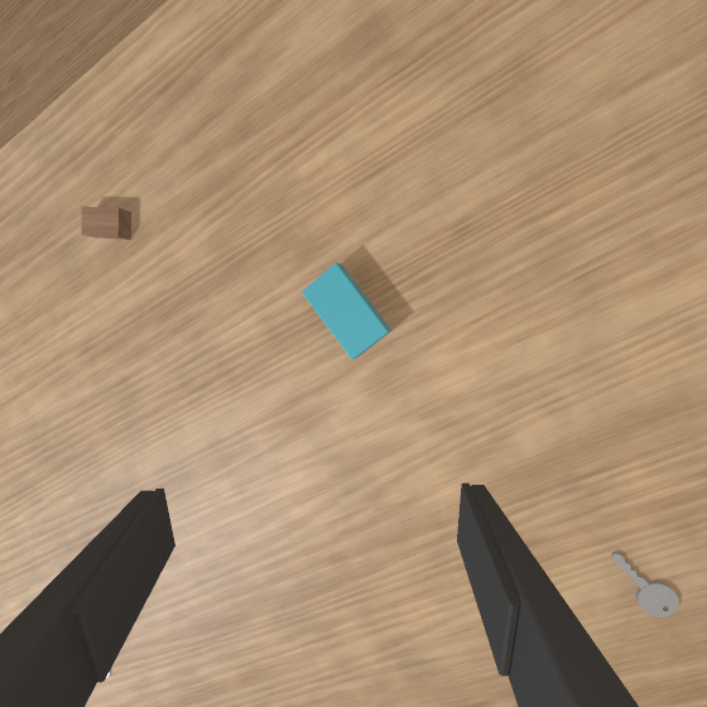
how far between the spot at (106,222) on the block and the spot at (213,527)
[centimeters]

30.2 centimeters

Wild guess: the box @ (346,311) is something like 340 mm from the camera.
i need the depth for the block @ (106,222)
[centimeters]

37.5 centimeters

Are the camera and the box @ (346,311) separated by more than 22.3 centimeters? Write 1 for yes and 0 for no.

1

